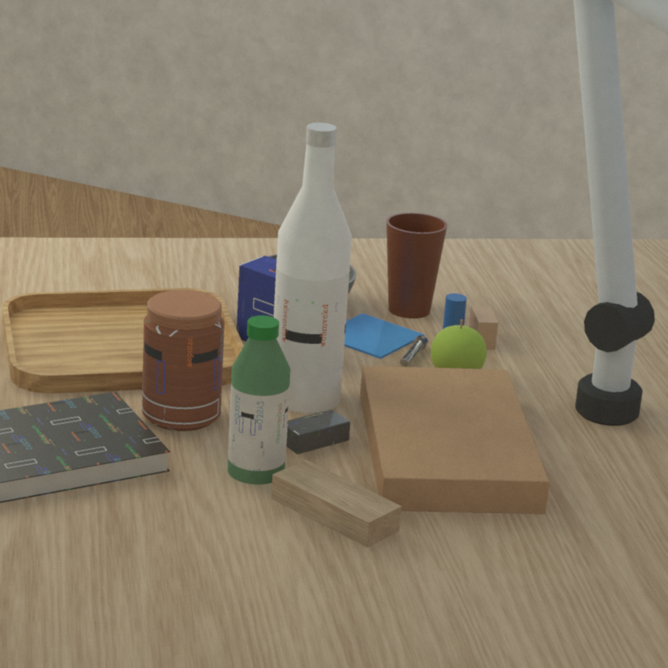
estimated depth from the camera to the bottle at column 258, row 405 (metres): 1.63
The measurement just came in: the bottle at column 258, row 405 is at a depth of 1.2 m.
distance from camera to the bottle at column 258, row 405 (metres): 1.2
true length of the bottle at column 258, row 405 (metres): 0.12
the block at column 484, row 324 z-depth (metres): 1.46
